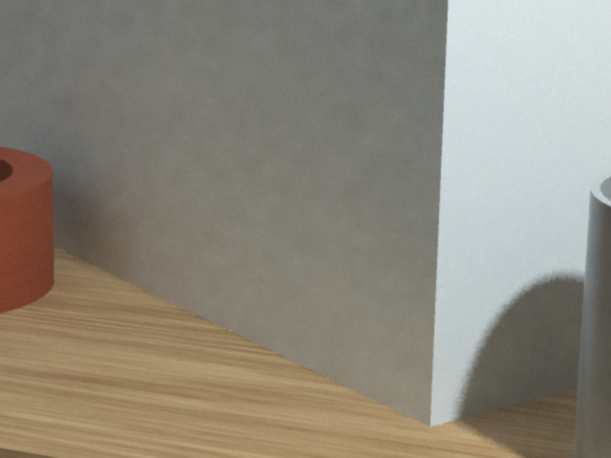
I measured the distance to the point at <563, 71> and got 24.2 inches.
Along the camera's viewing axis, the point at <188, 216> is 28.1 inches out.
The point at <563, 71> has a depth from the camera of 24.2 inches.
